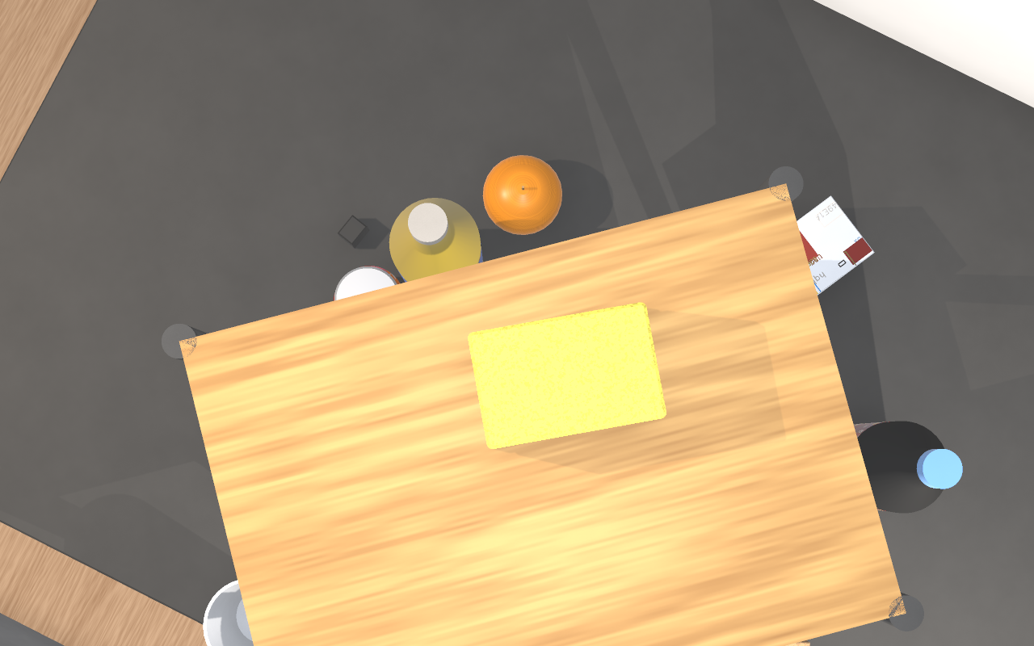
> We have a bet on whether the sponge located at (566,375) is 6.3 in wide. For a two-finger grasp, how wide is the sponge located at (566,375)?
I'd say 2.7 in.
